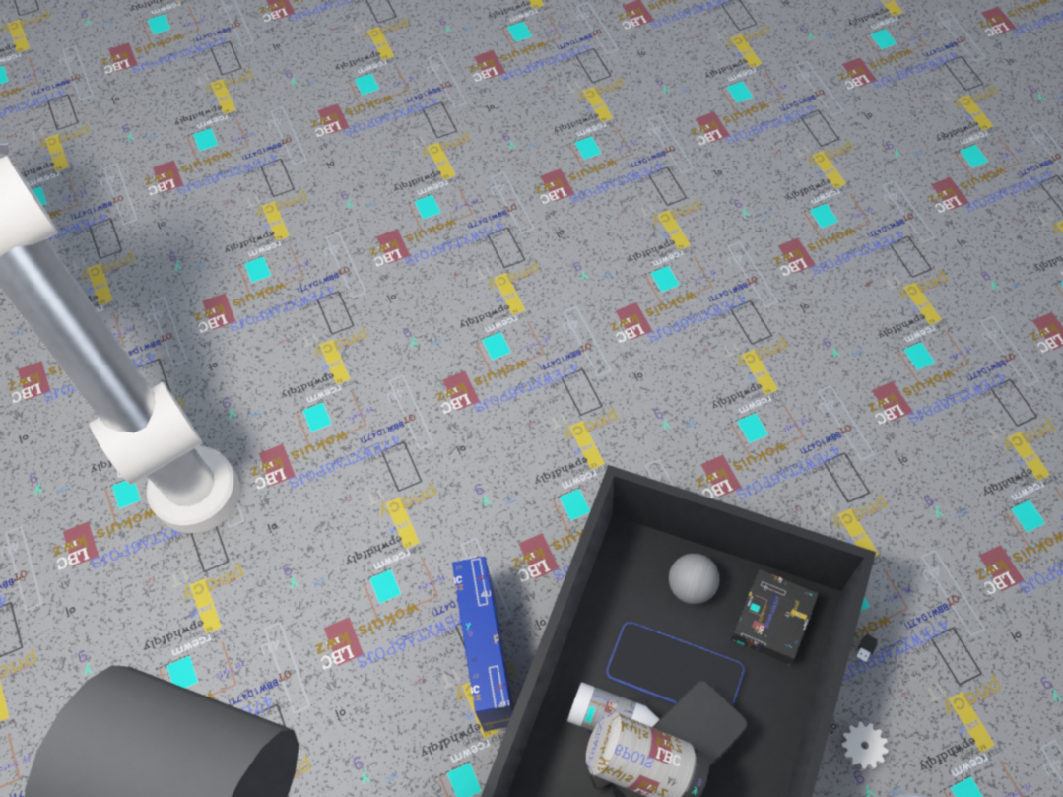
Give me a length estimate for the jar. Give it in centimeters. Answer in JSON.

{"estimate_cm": 12}

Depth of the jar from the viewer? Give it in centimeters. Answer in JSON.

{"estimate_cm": 105.8}

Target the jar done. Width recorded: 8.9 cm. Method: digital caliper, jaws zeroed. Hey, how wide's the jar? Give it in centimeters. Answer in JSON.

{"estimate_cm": 8.9}

